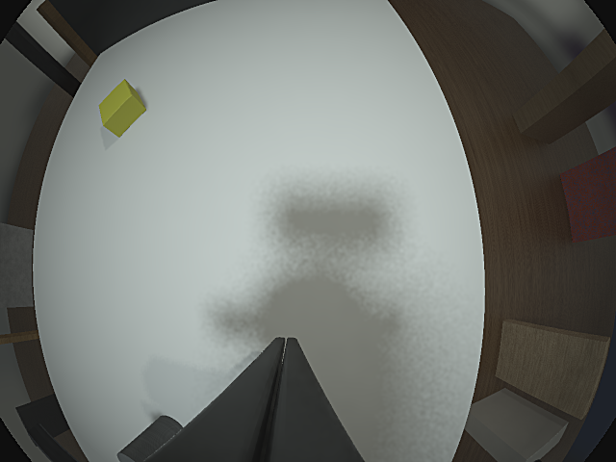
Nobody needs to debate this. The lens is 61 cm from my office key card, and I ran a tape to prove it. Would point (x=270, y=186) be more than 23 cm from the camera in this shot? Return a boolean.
False
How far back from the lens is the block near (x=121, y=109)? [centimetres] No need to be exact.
I'd estimate 14 cm.
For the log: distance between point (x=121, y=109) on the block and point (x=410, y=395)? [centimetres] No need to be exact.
Close to 35 cm.
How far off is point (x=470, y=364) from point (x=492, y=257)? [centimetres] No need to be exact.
Just about 117 cm.
